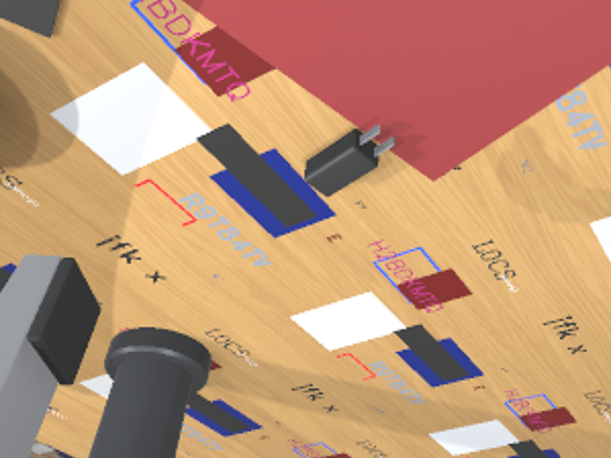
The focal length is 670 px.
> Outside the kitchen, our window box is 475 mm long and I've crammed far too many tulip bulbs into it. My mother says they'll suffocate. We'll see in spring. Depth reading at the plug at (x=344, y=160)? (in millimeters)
Somewhere near 387 mm.
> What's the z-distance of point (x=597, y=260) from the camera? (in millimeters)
I'd estimate 467 mm.
